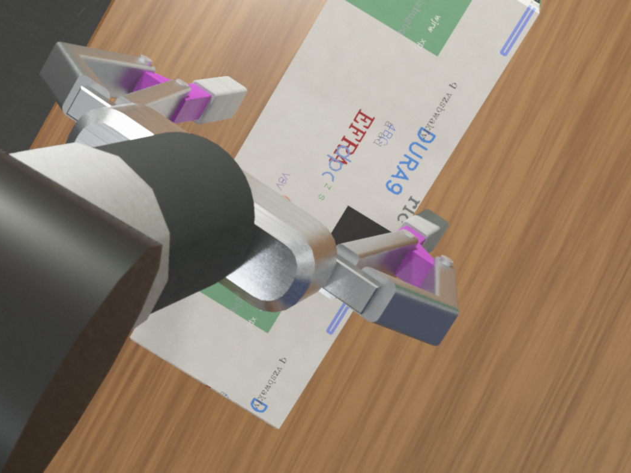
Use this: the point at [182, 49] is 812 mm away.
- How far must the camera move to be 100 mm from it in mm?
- 712 mm.
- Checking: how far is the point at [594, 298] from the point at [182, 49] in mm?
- 222 mm.
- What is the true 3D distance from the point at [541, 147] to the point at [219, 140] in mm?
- 149 mm.
